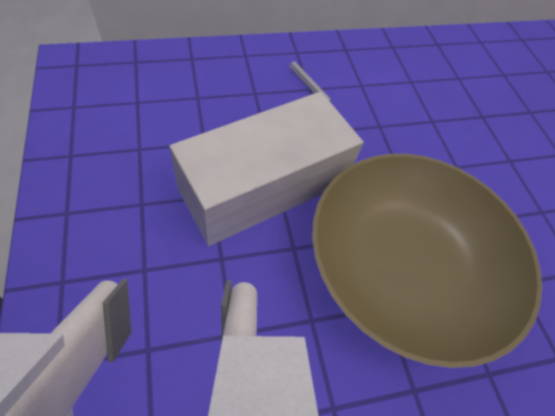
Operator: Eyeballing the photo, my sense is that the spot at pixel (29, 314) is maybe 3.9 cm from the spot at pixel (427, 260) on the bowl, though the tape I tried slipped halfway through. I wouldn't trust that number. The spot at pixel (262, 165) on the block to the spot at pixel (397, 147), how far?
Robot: Roughly 14.7 cm
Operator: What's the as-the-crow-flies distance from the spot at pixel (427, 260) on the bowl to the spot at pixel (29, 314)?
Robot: Roughly 26.6 cm
